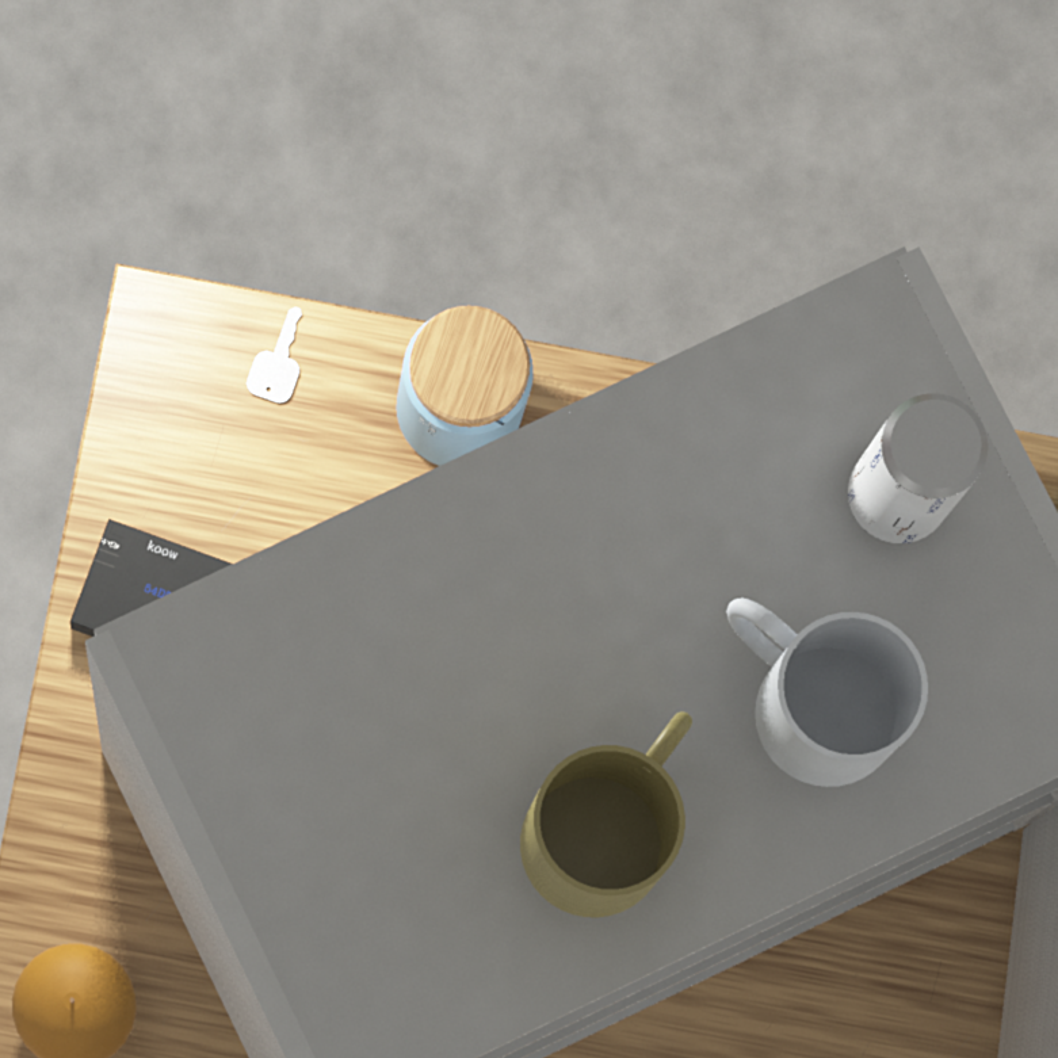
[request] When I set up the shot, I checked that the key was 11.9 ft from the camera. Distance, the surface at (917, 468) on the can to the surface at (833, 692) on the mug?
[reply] Roughly 0.7 ft
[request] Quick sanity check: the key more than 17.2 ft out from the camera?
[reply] No
